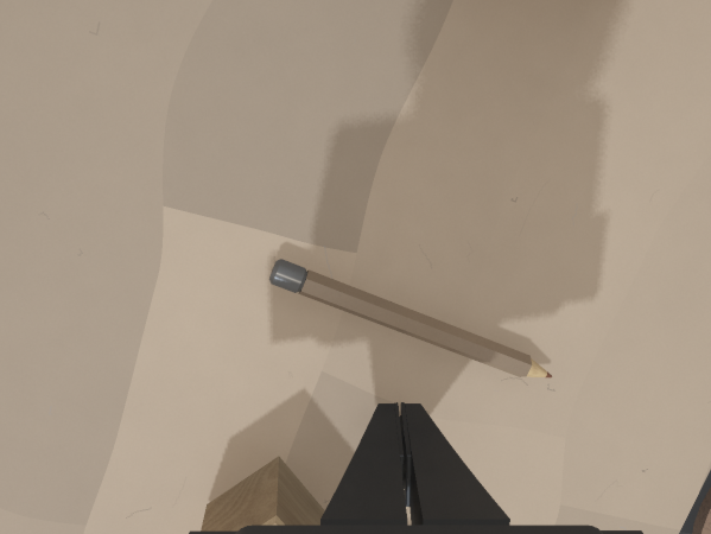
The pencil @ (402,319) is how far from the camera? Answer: 0.158 meters
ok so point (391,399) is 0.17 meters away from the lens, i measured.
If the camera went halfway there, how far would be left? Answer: 0.085 meters
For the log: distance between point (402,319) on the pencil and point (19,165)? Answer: 0.107 meters
